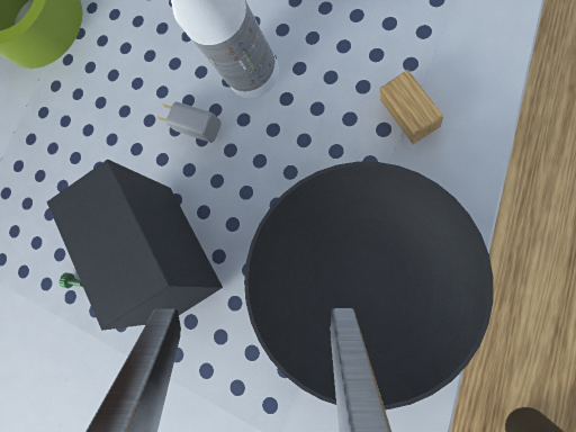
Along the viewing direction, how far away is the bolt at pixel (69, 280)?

0.414 m

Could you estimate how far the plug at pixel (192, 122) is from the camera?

0.392 m

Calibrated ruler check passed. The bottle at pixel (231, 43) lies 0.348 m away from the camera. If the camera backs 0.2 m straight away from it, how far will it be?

0.548 m

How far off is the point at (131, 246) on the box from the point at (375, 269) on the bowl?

0.2 m

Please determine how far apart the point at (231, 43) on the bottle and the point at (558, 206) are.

0.981 m

